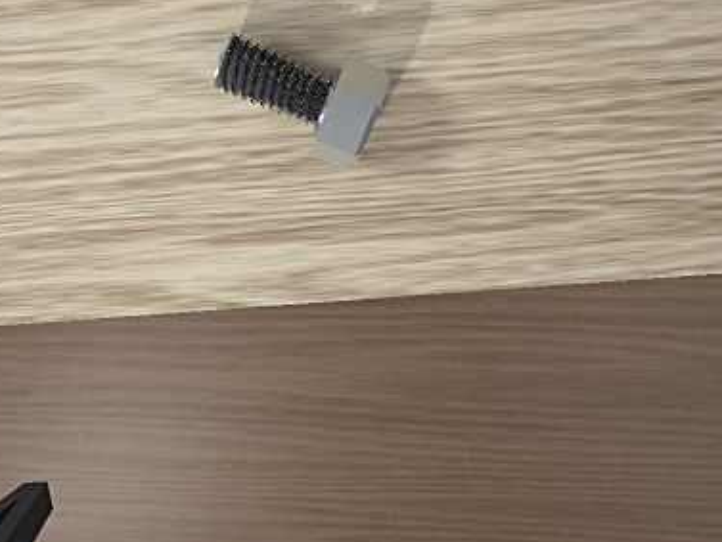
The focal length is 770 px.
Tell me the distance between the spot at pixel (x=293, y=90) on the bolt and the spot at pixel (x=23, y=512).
approximately 185 millimeters
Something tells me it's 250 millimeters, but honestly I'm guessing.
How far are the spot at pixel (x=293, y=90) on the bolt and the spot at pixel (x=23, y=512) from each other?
approximately 185 millimeters
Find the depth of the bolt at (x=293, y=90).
approximately 255 millimeters
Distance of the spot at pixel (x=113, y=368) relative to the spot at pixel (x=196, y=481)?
approximately 64 millimeters
